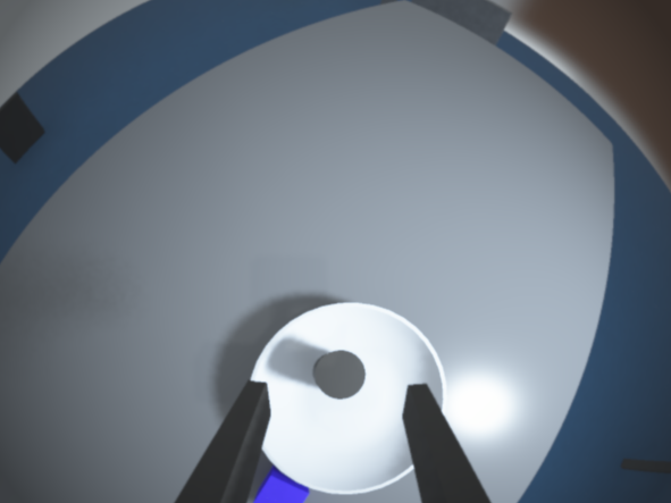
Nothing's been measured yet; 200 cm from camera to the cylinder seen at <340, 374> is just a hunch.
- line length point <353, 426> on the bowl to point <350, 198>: 23.5 cm
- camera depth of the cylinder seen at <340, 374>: 19.1 cm
